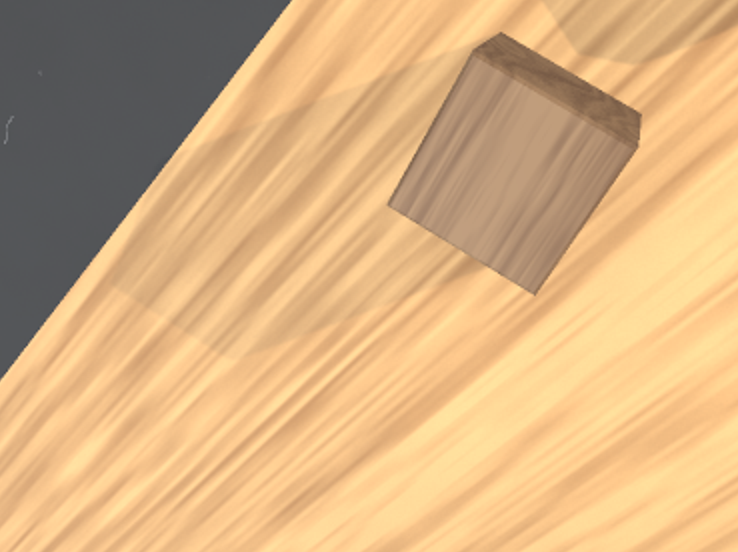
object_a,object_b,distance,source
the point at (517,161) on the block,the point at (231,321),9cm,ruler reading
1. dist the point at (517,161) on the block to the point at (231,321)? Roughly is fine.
It's 9cm, as stated.
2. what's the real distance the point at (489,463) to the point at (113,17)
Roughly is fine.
13cm
